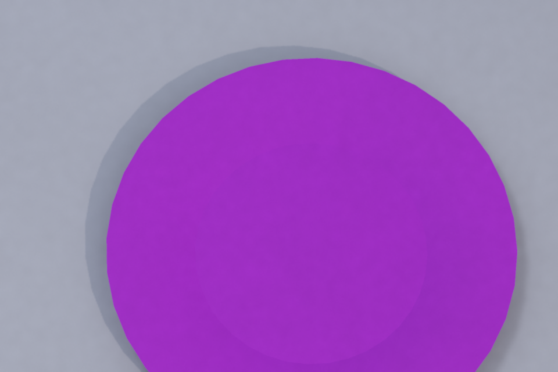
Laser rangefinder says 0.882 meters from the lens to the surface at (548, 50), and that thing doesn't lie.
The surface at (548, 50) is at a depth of 0.882 meters.
